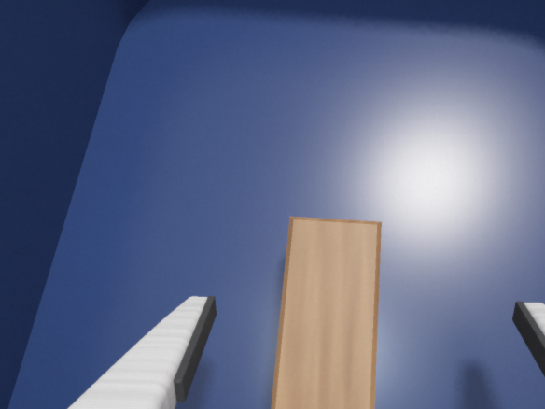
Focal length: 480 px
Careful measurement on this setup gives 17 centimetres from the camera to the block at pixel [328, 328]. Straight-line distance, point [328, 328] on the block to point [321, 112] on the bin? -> 11.1 centimetres
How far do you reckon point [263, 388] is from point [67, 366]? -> 8.5 centimetres
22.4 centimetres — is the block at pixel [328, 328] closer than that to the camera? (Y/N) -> Y
